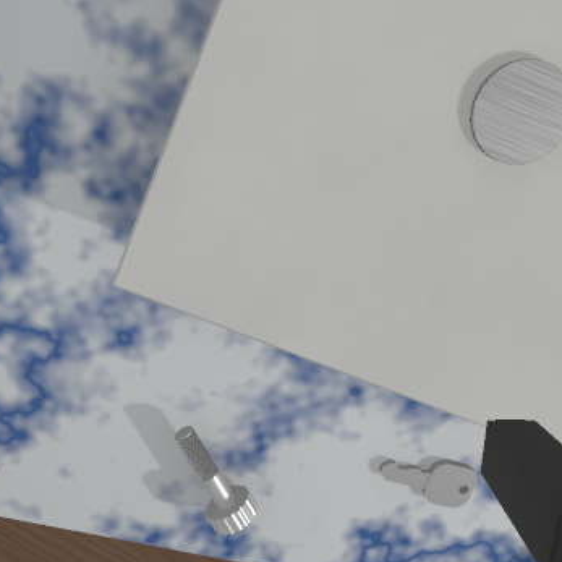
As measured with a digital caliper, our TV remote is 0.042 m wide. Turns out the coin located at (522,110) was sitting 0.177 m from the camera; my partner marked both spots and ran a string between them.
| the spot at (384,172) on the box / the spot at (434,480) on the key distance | 0.147 m |
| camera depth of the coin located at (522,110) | 0.177 m |
